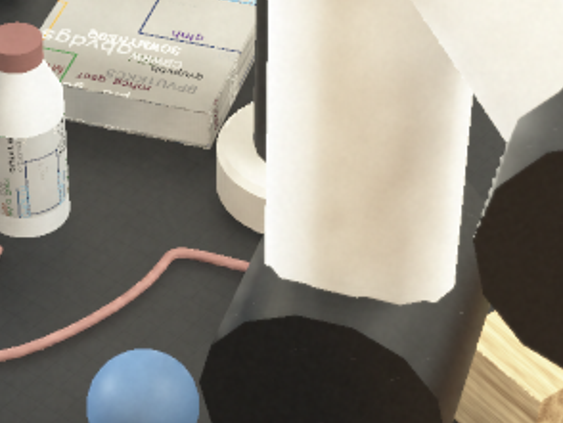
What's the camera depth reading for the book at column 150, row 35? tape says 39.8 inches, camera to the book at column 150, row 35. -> 39.8 inches
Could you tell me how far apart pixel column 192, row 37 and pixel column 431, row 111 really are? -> 17.7 inches
